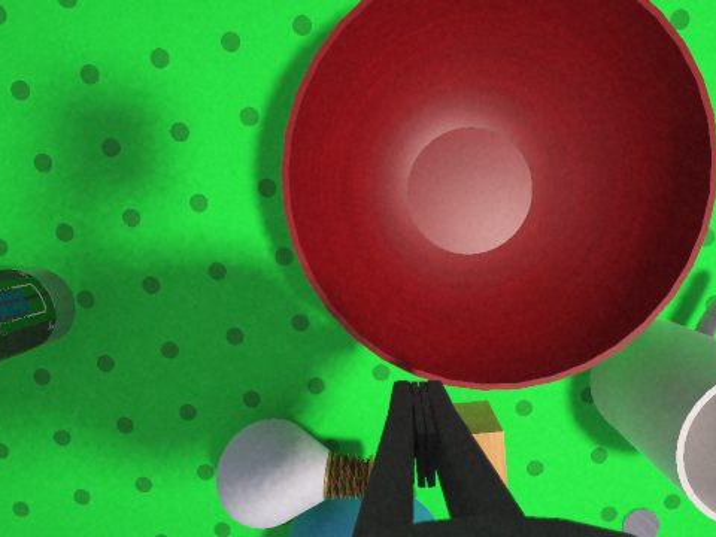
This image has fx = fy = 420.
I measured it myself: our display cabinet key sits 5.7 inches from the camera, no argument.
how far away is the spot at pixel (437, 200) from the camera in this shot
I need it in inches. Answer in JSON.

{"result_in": 9.5}

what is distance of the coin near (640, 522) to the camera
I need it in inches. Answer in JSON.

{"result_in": 10.1}

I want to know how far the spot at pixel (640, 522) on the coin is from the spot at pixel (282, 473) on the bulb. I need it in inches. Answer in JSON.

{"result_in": 9.2}

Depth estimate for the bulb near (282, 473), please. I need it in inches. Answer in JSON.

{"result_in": 8.7}

